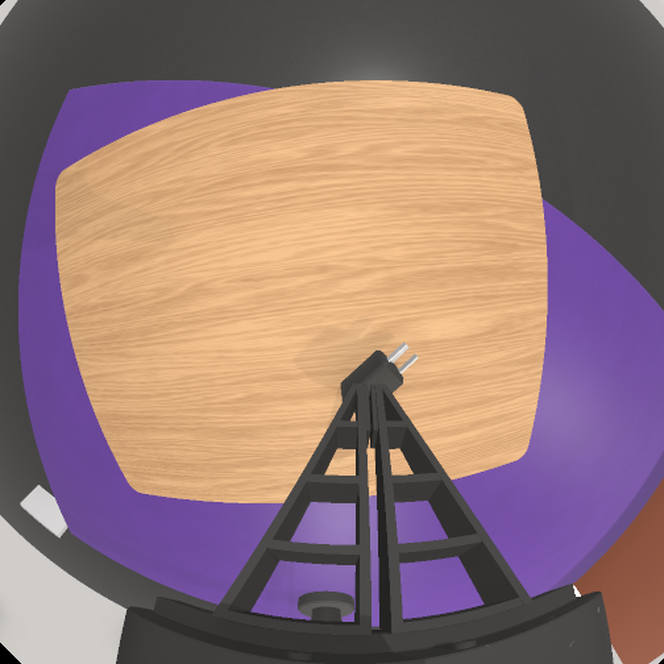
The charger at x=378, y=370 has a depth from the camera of 19.2 cm.
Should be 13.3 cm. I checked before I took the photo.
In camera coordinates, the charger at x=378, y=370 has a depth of 13.3 cm.
